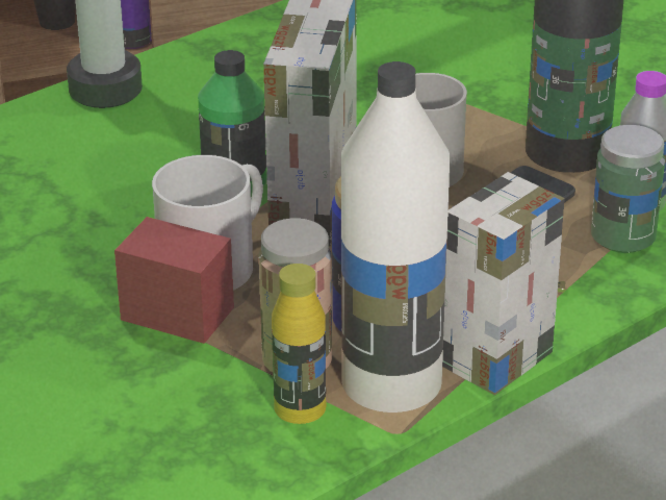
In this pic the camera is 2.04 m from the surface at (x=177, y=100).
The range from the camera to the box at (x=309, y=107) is 1.72 m.
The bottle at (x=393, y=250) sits 1.51 m from the camera.
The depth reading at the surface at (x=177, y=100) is 2.04 m.
